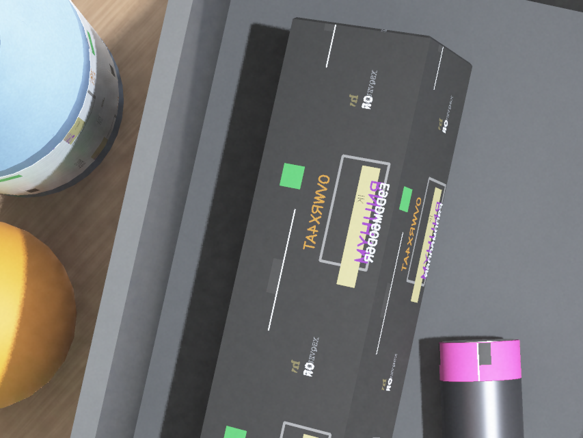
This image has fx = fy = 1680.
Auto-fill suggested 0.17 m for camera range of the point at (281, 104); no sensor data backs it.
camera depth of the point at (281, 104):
0.52 m
